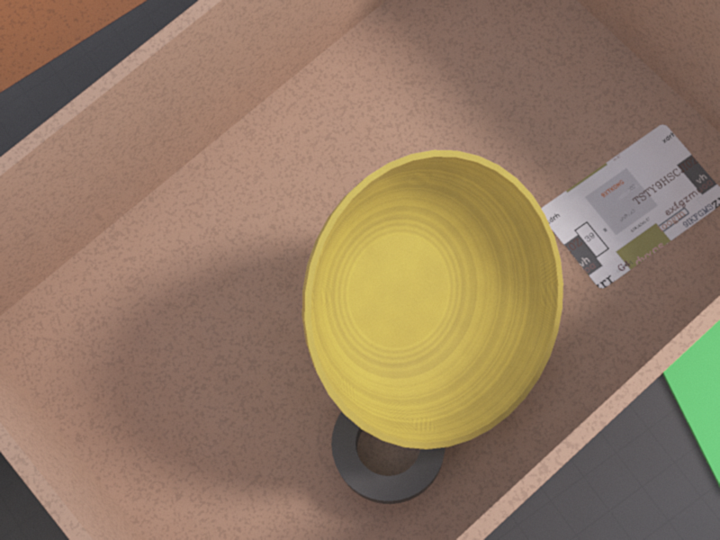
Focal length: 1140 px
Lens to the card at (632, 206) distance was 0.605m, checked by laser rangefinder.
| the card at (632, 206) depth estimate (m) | 0.605 |
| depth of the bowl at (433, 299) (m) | 0.573 |
